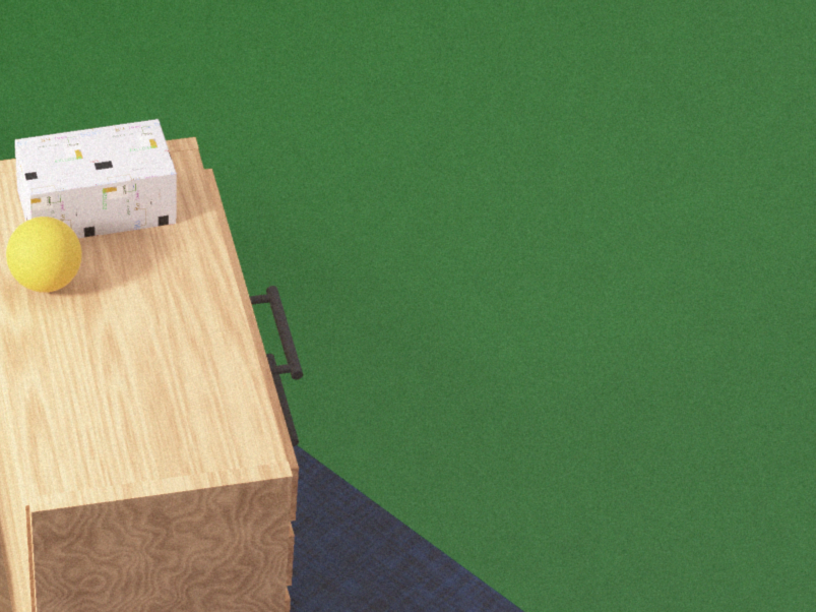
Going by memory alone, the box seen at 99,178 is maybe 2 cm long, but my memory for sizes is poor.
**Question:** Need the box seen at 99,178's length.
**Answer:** 14 cm or so.

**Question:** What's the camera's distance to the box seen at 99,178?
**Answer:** The depth is 227 cm.

